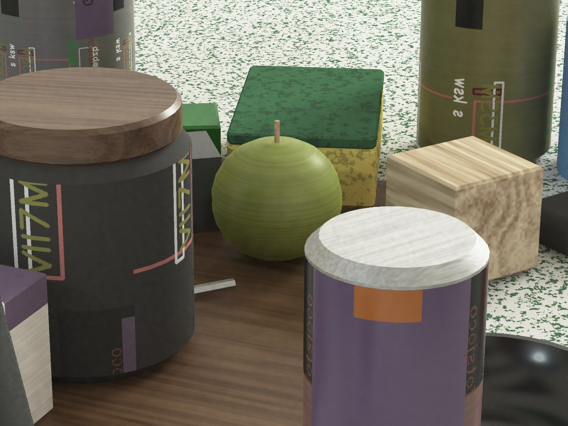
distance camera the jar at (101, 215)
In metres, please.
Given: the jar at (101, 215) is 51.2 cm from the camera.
0.512 m.

